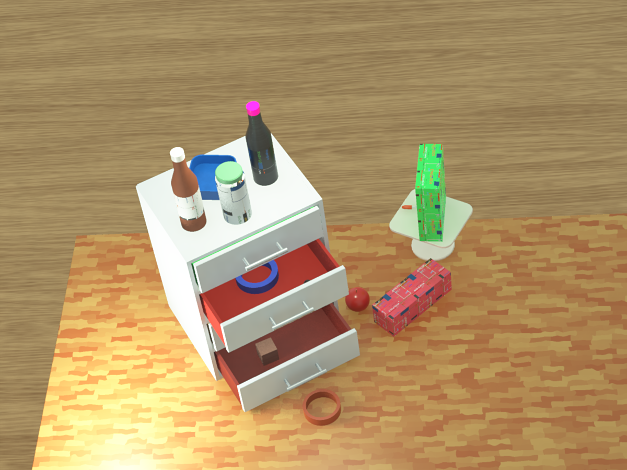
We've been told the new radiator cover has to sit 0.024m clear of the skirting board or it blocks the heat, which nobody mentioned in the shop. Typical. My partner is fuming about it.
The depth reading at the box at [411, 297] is 3.86m.
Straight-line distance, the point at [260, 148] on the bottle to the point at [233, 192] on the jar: 0.14m.
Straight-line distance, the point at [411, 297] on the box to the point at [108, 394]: 0.79m.
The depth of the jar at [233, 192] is 3.48m.
